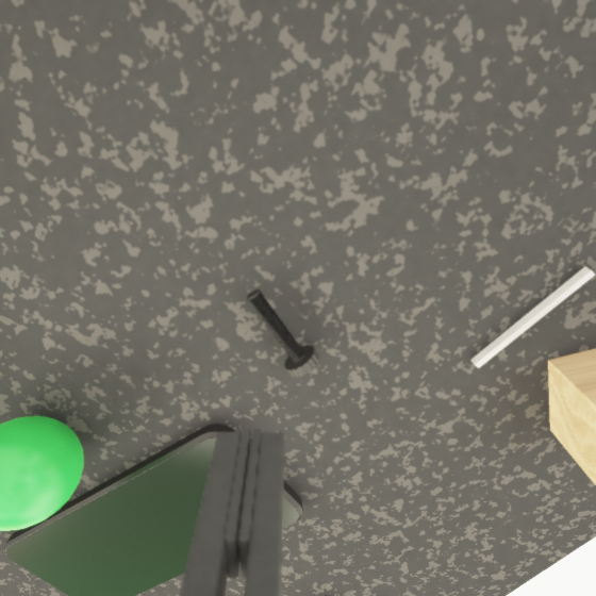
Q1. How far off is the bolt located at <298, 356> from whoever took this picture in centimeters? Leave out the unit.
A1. 15.3

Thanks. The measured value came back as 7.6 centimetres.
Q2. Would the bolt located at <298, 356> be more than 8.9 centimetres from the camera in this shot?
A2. No

